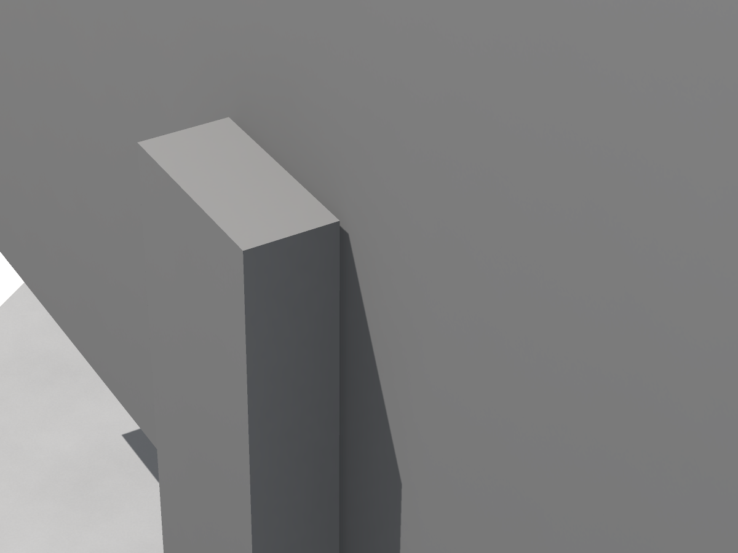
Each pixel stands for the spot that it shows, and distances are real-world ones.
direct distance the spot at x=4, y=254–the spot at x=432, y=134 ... 0.33 metres.
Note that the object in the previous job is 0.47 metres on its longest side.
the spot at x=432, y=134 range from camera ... 0.41 metres.
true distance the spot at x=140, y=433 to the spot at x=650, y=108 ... 0.53 metres.
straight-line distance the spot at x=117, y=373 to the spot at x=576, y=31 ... 0.32 metres.
